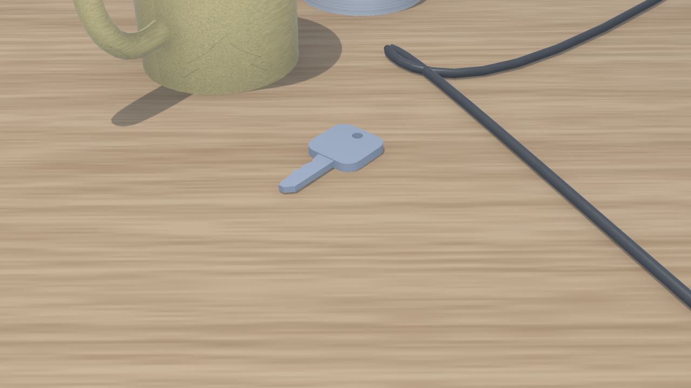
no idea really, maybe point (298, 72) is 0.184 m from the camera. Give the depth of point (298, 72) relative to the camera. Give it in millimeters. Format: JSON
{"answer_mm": 371}
